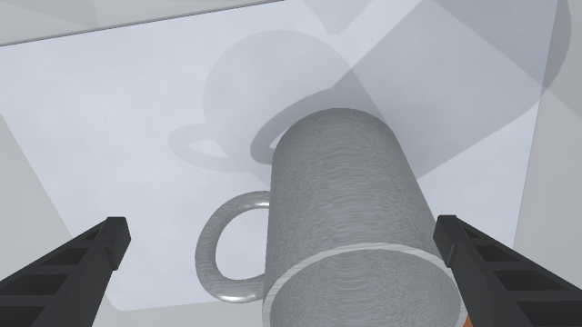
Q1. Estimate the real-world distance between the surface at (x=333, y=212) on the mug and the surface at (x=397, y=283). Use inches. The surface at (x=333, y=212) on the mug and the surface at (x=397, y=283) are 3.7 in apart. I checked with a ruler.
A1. Measured in 3D, the distance from the surface at (x=333, y=212) on the mug to the surface at (x=397, y=283) is 3.7 in.

